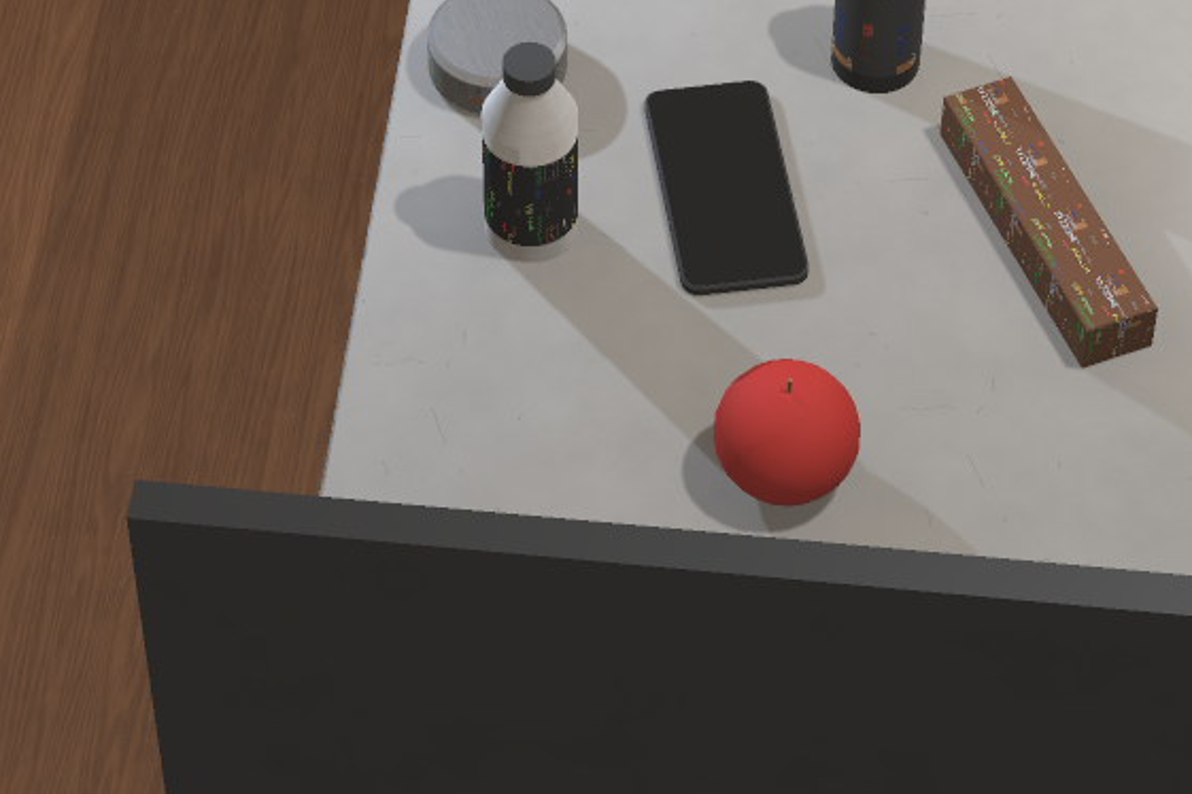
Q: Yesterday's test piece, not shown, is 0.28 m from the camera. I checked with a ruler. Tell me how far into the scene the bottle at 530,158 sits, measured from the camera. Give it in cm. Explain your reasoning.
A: Real size ≈ 5.3 cm
Opposite edges: (483, 152), (576, 152)
Size in the image = 576 - 483 = 93 px
Focal length ≈ 4050 px
Distance from the camera = focal length · real size / size in the image = 4050 · 5.3 / 93 = 230.8 cm
